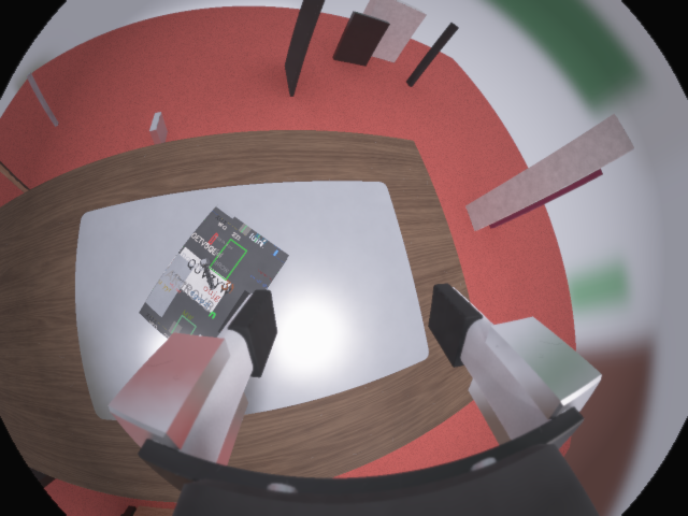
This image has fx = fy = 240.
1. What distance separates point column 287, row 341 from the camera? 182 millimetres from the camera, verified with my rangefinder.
182 millimetres.
